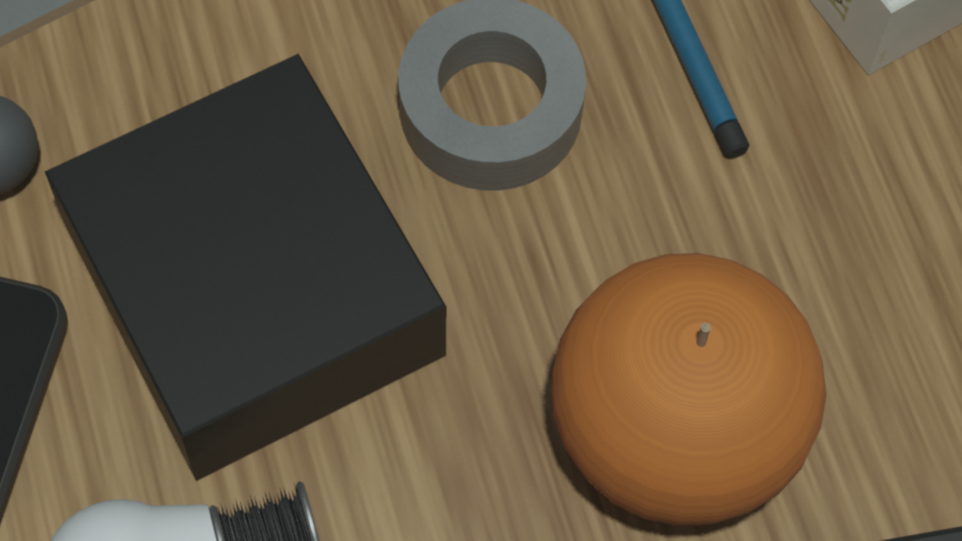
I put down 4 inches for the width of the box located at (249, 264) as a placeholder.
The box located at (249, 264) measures 3 inches across.
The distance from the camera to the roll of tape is 25 inches.
